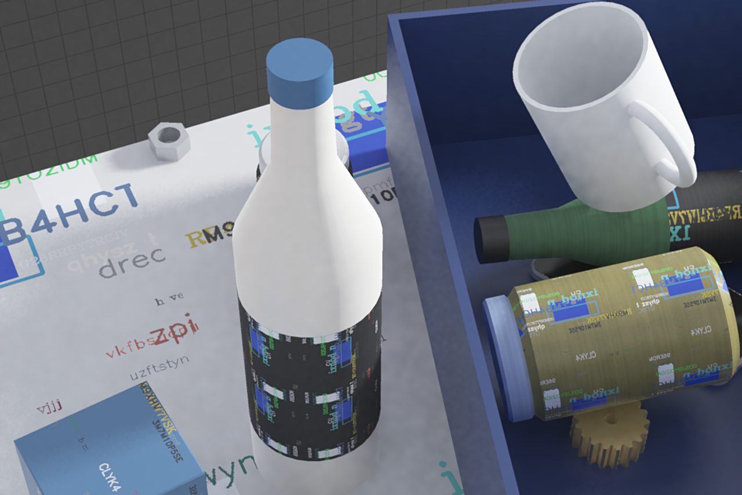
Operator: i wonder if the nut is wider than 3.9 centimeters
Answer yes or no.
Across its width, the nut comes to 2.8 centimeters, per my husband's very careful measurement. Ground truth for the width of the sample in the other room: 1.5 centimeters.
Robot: No.
